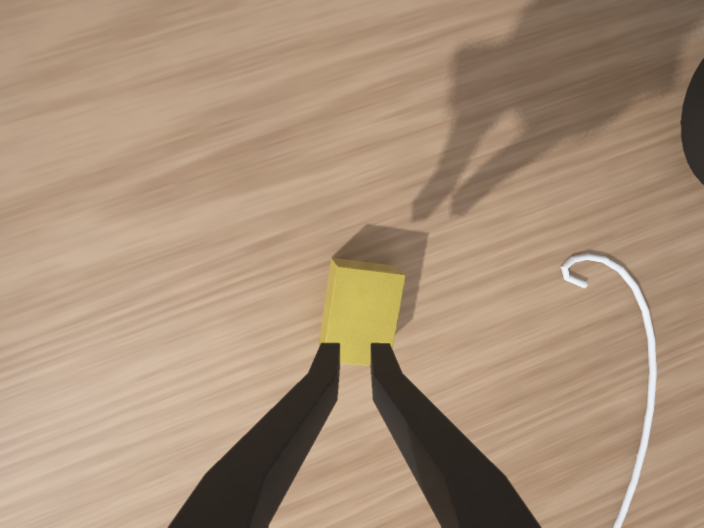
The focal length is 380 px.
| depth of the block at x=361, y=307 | 16.6 centimetres |
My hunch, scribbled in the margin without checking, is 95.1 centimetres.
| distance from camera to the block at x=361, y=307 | 16.6 centimetres |
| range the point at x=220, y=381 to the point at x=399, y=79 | 16.6 centimetres |
